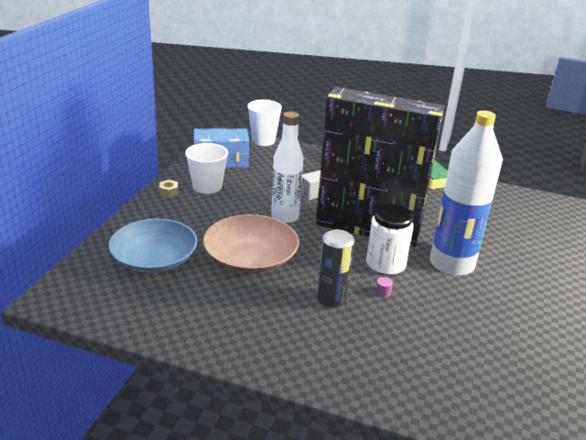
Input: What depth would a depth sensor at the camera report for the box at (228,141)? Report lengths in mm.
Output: Roughly 1524 millimetres.
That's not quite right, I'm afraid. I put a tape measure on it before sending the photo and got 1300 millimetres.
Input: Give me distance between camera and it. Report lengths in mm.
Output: 1300 millimetres.
